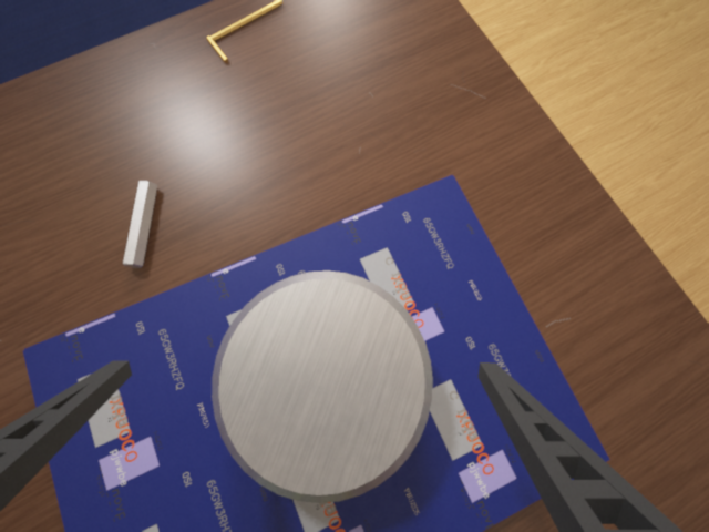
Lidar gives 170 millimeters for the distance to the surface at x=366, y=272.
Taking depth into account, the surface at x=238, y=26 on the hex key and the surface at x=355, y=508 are 272 millimeters apart.
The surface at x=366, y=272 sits 170 millimeters from the camera.
